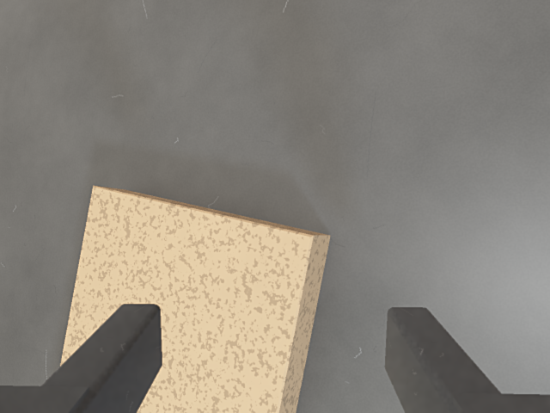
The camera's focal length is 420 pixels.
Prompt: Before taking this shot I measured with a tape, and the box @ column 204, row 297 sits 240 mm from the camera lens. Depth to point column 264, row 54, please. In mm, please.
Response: 269 mm

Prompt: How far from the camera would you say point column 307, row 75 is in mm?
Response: 255 mm

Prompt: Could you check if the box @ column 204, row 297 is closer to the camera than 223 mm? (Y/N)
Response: N

